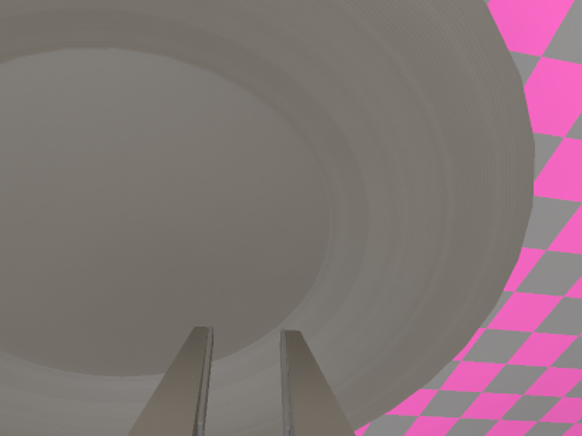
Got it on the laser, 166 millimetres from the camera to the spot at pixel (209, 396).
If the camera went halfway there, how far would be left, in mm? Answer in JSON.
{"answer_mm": 83}
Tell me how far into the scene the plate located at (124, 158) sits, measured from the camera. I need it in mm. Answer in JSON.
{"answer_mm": 113}
